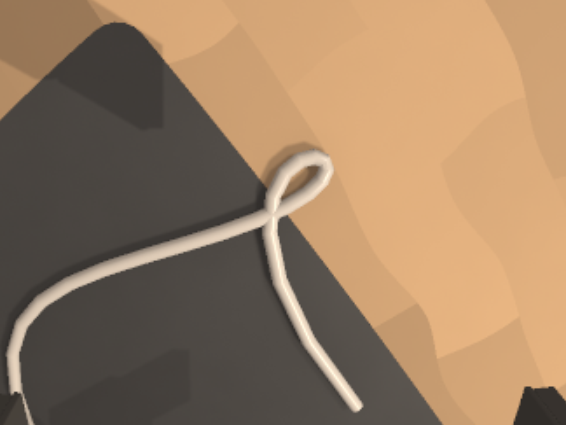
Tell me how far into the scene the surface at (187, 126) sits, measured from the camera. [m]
about 0.193 m
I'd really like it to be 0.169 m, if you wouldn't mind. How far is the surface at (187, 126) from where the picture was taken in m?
about 0.193 m
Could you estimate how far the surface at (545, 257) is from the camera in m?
about 0.22 m
